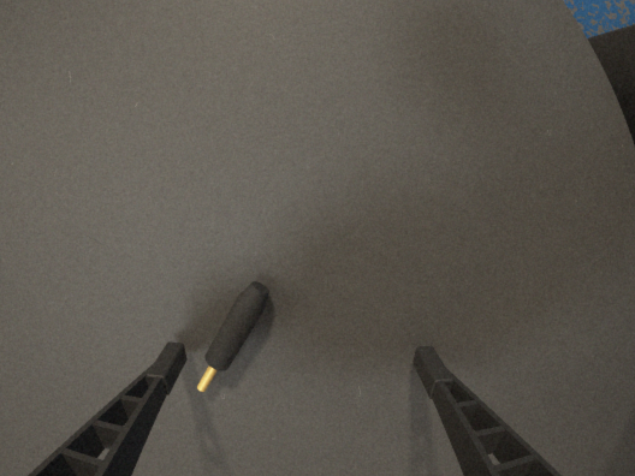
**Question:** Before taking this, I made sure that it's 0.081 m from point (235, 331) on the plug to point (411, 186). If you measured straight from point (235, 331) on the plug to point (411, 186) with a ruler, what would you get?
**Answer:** 0.081 m.

